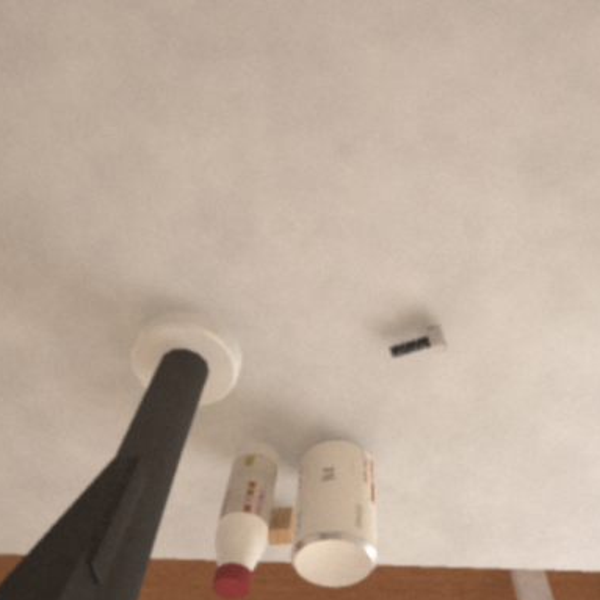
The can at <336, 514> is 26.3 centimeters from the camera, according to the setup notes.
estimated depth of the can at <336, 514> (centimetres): 26.3
